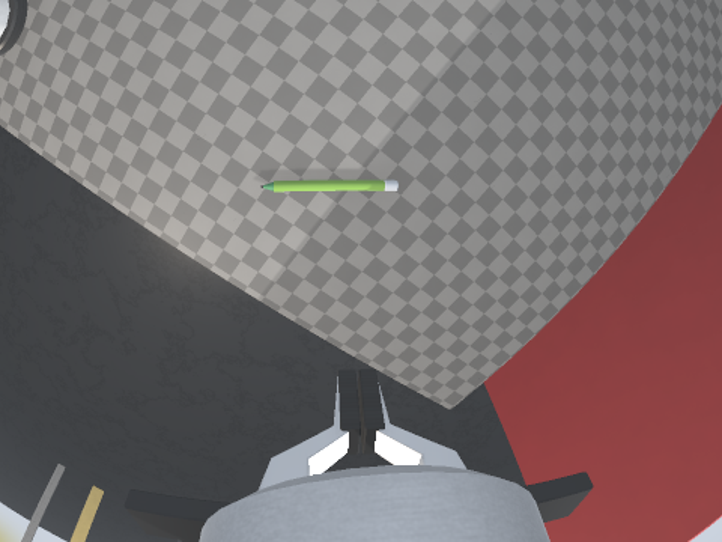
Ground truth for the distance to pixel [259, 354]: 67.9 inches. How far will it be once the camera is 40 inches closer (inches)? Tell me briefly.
It works out to 27.9 inches.

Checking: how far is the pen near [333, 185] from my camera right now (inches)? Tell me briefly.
17.7 inches from the camera.

